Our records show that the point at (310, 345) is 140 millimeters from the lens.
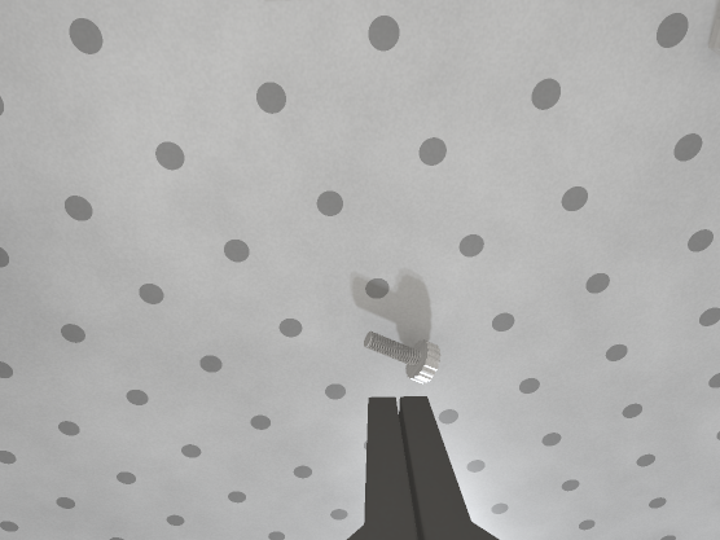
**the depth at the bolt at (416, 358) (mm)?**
135

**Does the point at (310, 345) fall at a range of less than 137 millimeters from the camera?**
No

